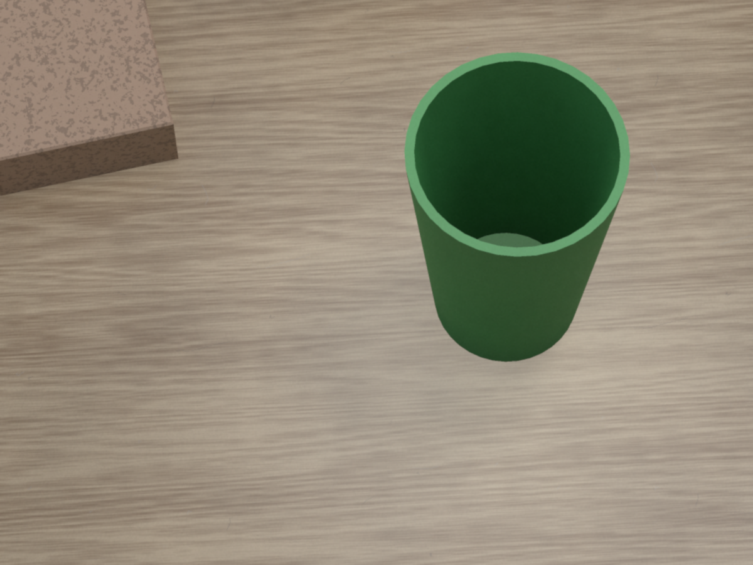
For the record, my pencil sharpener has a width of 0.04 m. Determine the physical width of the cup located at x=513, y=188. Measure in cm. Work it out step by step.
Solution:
Depth ≈ 101.9 cm
Edges: (418, 226), (626, 181)
Size in the image = √((626 − 418)² + (226 − 181)²) = 213 px
Focal length ≈ 3290 px
Actual size = depth × size in the image ÷ focal length = 101.9 × 213 ÷ 3290 = 6.6 cm
